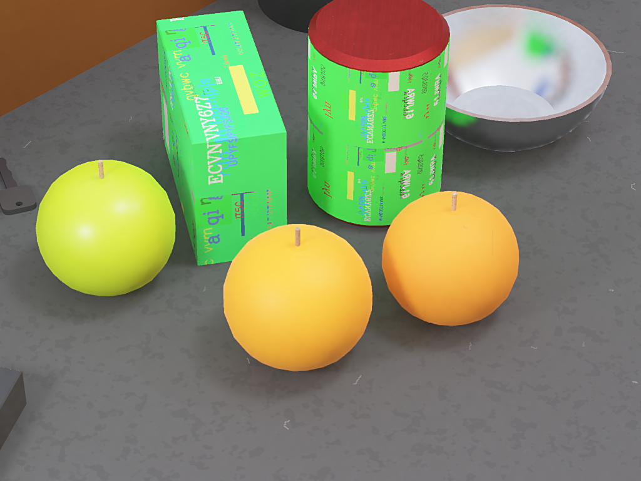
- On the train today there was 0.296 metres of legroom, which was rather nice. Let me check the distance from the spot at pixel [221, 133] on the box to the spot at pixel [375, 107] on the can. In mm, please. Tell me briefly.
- The distance is about 81 mm.
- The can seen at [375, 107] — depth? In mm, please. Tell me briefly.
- The can seen at [375, 107] sits about 937 mm away.
